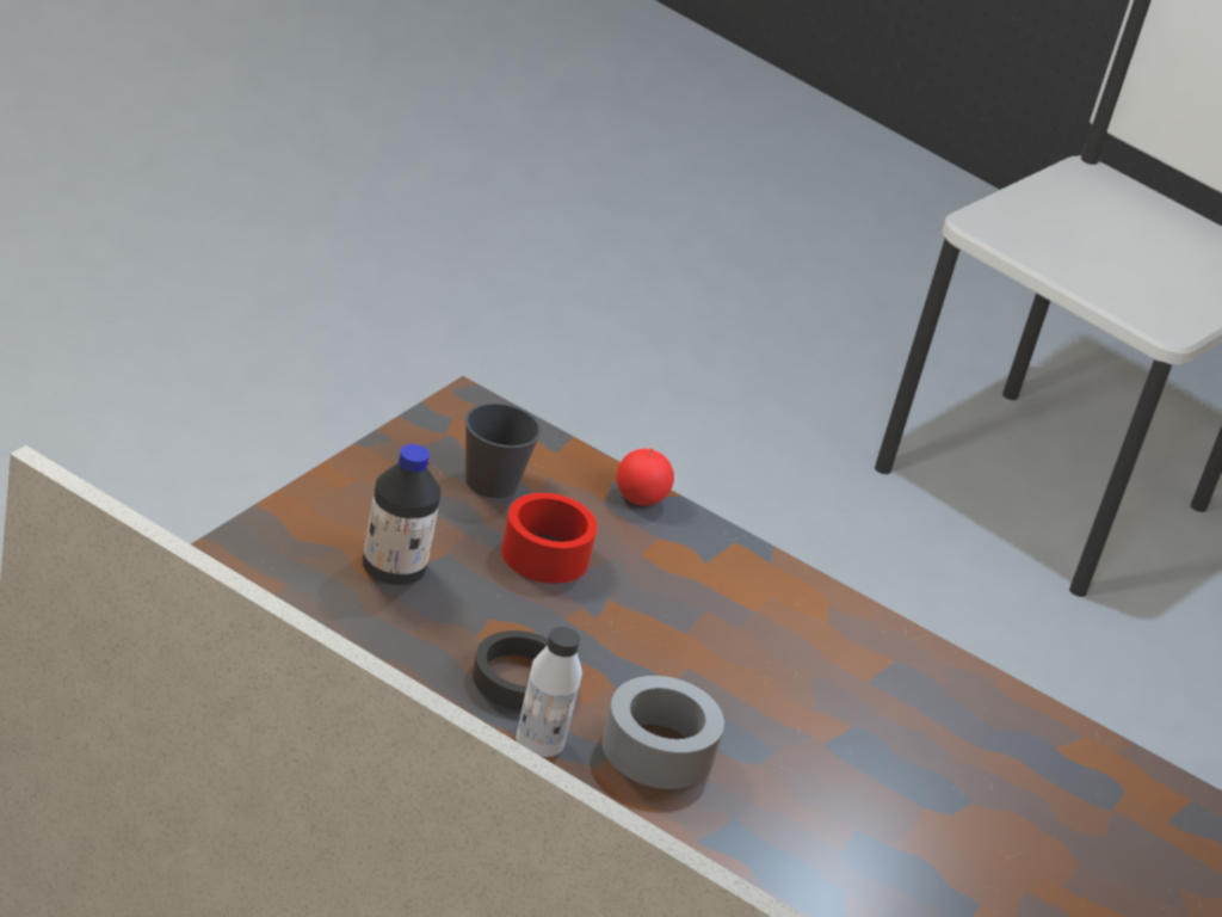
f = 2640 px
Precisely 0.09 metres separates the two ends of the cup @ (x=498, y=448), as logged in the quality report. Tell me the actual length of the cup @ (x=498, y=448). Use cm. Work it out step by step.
Actual size = 9.0 cm (as stated)
So the length is 9.0 cm.
